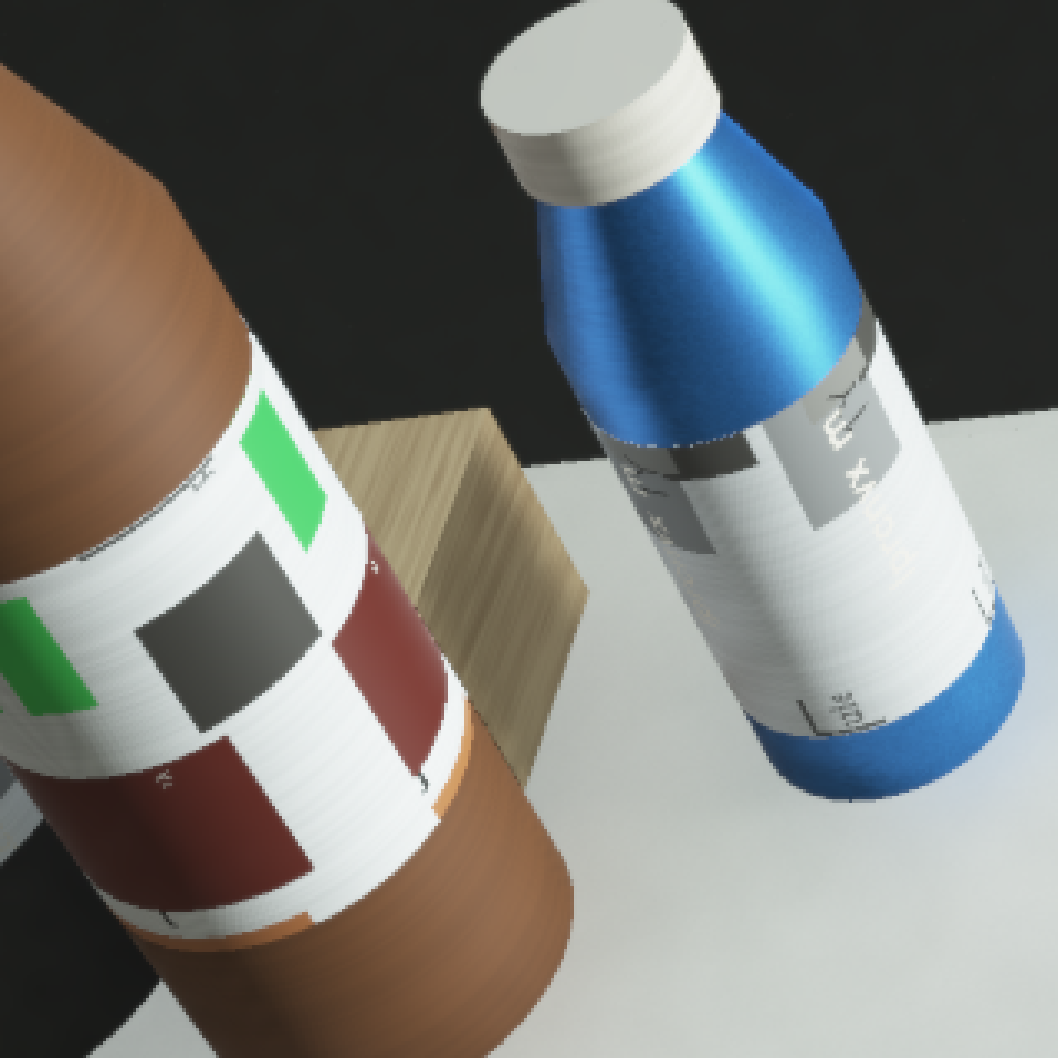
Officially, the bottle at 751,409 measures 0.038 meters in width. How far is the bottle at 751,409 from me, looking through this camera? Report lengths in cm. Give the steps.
Physical span ≈ 3.8 cm (your figure)
Endpoints: (612, 463), (879, 329)
Span in the image = √((879 - 612)² + (463 - 329)²) = 299 px
Focal length ≈ 3710 px
Depth = focal length · physical span / span in the image = 3710 · 3.8 / 299 = 47.2 cm
